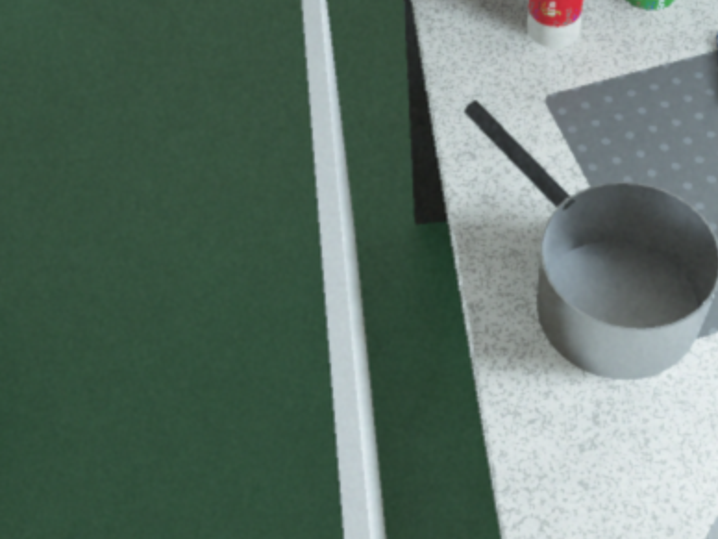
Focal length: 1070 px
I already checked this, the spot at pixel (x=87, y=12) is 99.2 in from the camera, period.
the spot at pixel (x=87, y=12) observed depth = 99.2 in
